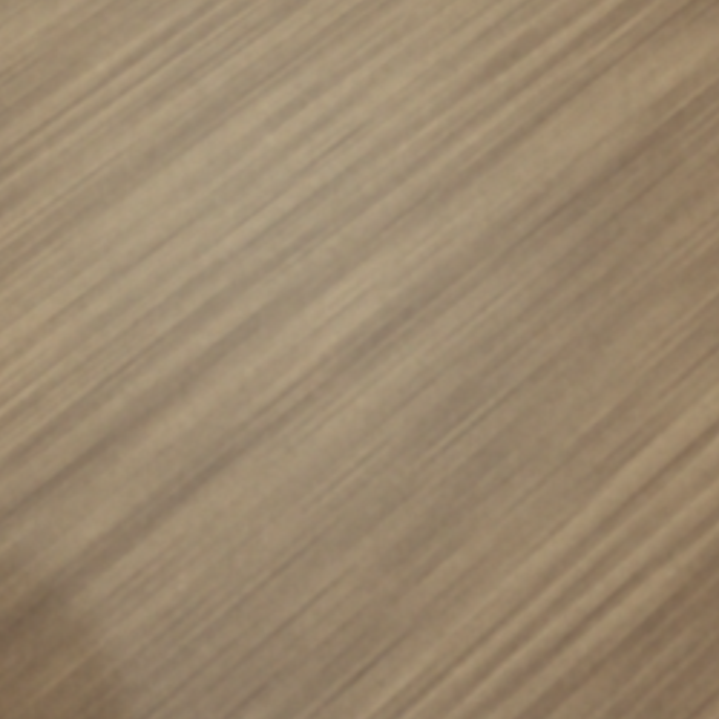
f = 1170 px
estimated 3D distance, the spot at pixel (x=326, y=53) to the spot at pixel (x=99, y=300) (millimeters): 84
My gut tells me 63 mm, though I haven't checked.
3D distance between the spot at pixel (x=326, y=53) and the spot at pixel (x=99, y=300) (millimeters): 84
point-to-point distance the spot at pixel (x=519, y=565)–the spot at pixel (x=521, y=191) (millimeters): 91
